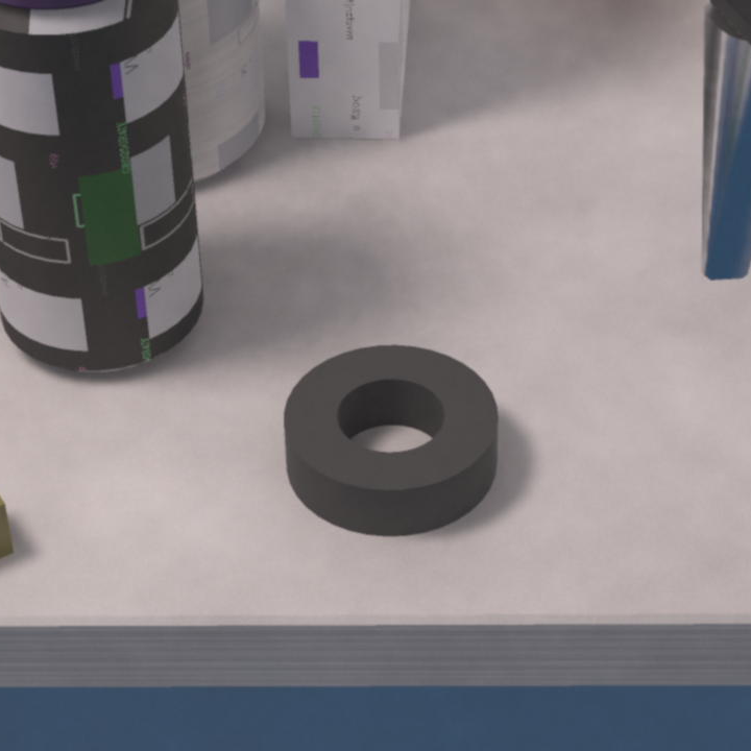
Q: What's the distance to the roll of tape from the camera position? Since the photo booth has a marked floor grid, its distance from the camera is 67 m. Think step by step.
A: 67 m can't be right, so I'll go by the picture.
Real size ≈ 6.2 cm
Edges: (285, 441), (497, 441)
Size in the image = 497 - 285 = 212 px
Focal length ≈ 2290 px
Depth = focal length · real size / size in the image = 2290 · 6.2 / 212 = 67.0 cm
